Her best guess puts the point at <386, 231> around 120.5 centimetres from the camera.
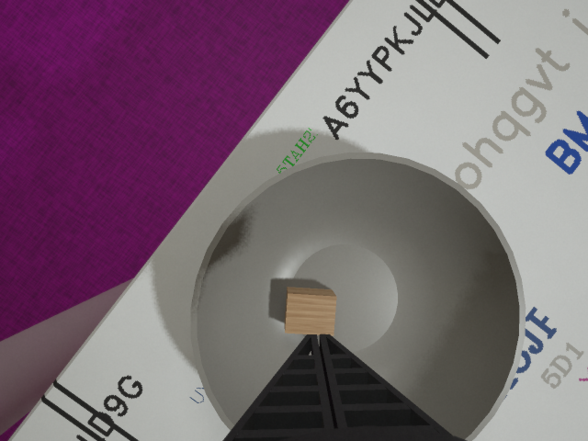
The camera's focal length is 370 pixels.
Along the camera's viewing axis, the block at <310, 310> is 20.5 centimetres out.
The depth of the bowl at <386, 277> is 22.5 centimetres.
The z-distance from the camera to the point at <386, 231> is 22 centimetres.
